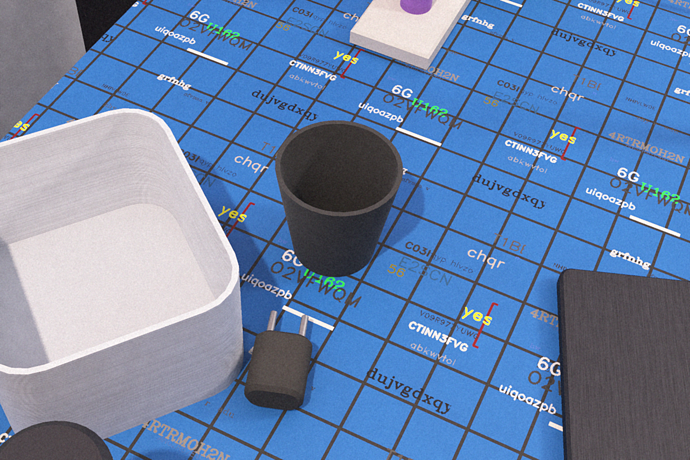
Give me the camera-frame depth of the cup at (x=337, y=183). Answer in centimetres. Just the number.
64.4
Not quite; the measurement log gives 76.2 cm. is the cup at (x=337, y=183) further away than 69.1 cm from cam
Yep
